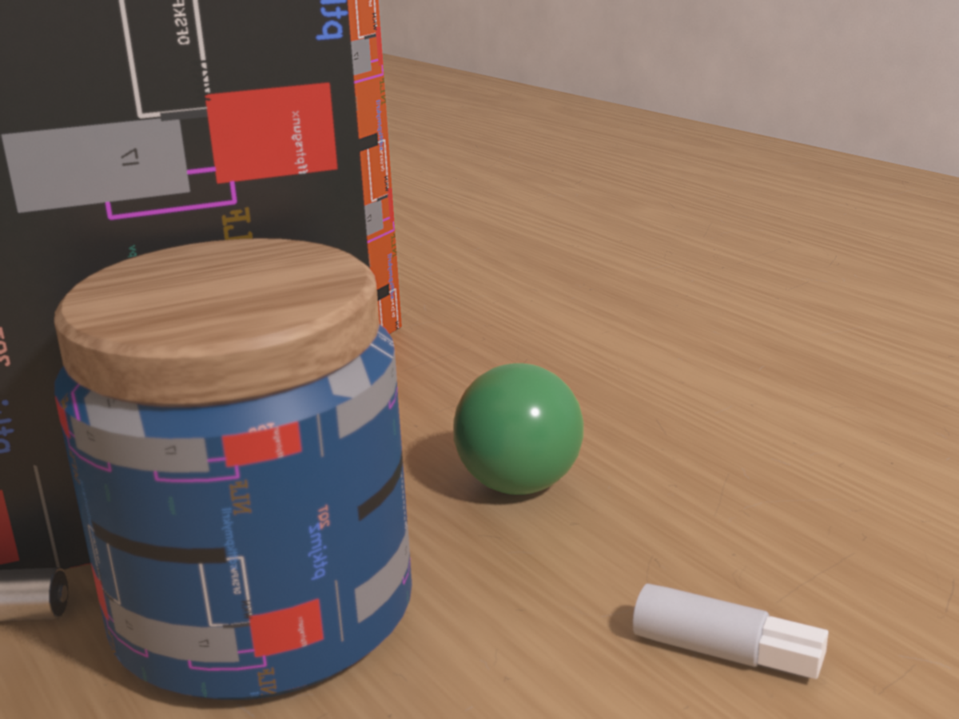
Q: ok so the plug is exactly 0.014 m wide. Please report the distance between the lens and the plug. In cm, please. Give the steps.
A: Physical size = 1.4 cm (your figure)
Edge pixels: (723, 657), (736, 604)
Size in pixels = √((736 − 723)² + (657 − 604)²) = 55 px
Focal length ≈ 1120 px
Distance = focal length × physical size ÷ size in pixels = 1120 × 1.4 ÷ 55 = 28.5 cm
